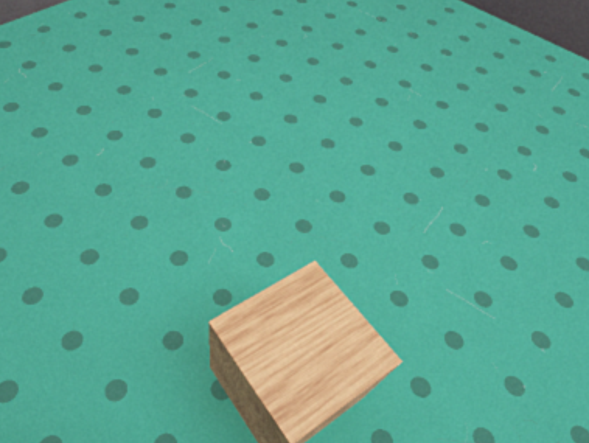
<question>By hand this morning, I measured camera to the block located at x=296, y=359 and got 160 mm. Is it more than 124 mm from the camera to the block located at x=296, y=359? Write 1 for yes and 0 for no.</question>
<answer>1</answer>
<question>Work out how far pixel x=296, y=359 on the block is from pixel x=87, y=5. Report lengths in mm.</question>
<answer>383 mm.</answer>
